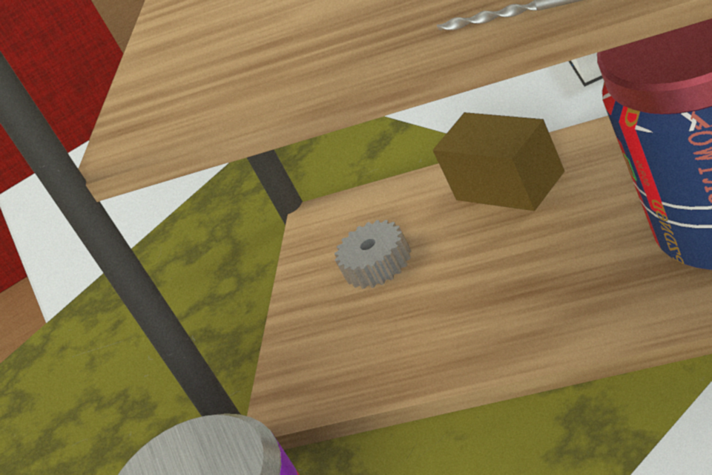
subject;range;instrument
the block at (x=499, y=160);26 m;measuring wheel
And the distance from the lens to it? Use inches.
It looks closer to 26.5 in, so I'd double-check that 26 m.
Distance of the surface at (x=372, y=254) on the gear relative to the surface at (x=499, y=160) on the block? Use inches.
approx. 3 in
